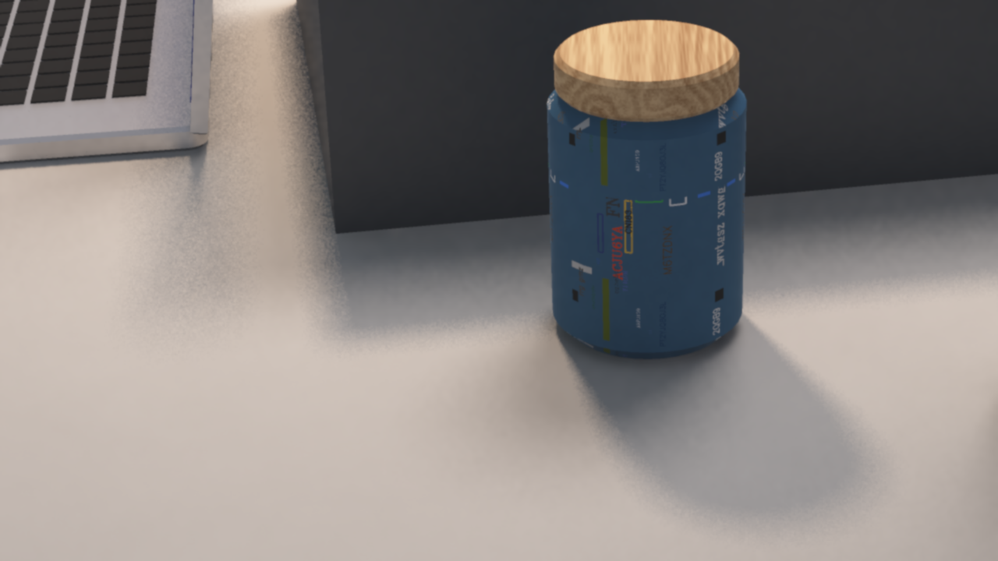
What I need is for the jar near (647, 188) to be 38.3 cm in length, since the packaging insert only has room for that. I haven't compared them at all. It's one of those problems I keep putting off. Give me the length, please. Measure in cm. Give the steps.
Depth ≈ 77.8 cm
Endpoints: (646, 20), (646, 358)
Apparent size = 358 − 20 = 338 px
Focal length ≈ 2130 px
Physical size = depth × apparent size / focal length = 77.8 × 338 / 2130 = 12.3 cm
